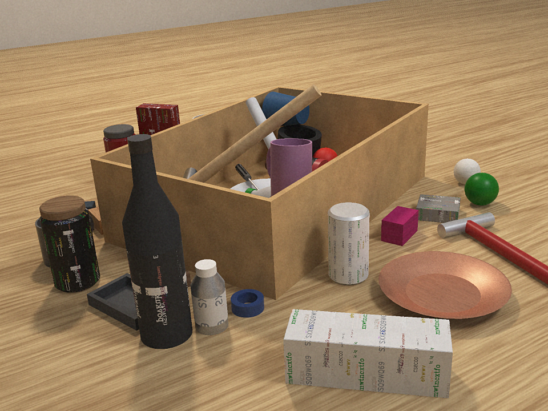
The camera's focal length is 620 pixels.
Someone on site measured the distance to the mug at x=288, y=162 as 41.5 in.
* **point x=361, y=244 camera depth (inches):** 38.8
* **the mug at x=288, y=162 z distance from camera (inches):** 41.5
